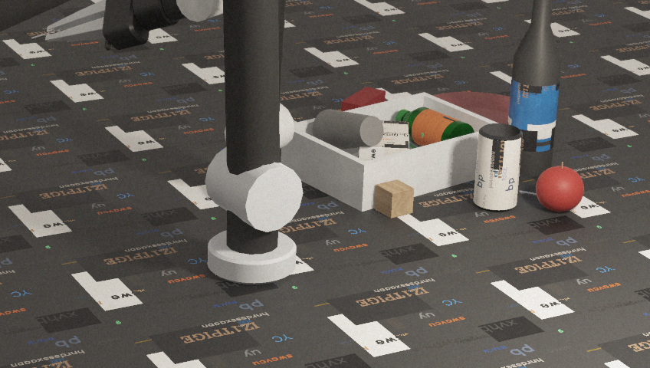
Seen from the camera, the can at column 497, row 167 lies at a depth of 2.61 metres.
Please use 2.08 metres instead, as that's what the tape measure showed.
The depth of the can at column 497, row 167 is 2.08 metres.
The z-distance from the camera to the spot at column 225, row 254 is 1.89 metres.
